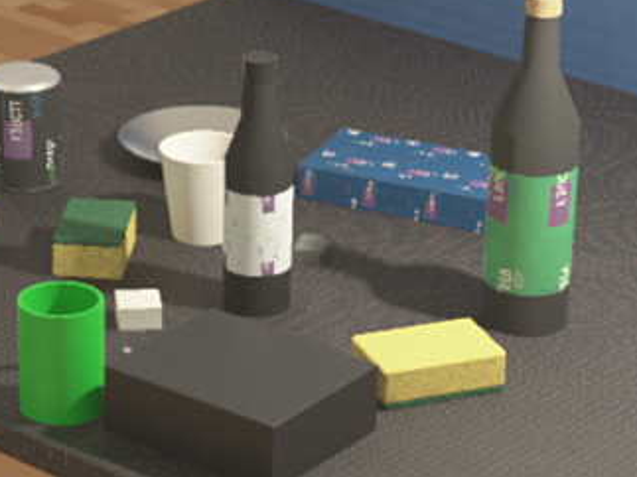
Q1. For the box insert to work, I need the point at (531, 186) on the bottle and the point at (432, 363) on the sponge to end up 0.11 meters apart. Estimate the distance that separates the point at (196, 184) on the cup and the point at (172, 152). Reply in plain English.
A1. I get 0.06 meters.

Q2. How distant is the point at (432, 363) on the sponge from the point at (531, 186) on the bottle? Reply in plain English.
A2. It's about 0.19 meters.

